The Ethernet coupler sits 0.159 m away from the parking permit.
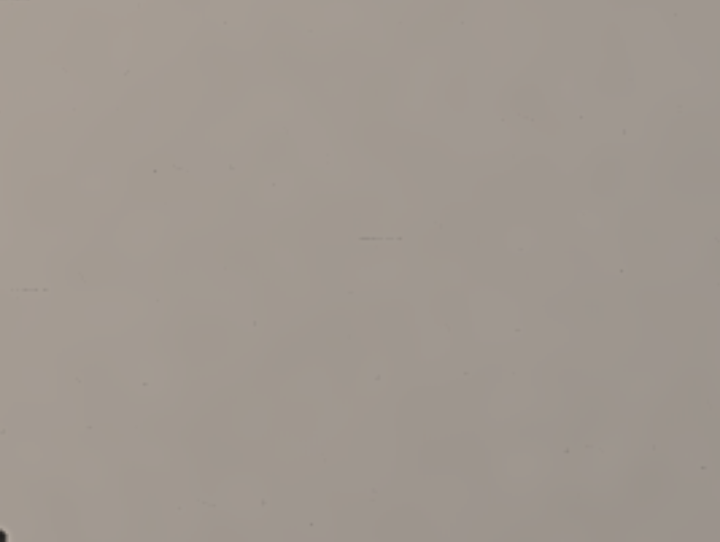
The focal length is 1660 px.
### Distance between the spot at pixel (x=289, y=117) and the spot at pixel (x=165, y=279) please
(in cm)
~3.4 centimeters.

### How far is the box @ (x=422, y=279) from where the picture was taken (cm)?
~24.9 centimeters.

